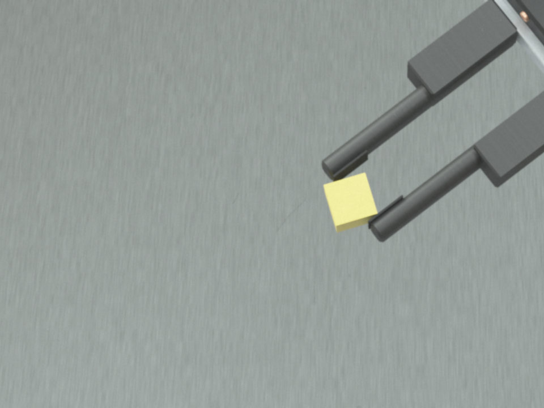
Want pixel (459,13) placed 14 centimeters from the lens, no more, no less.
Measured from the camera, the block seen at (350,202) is 96 centimeters away.
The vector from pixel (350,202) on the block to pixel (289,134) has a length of 125 centimeters.
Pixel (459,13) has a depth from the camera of 228 centimeters.
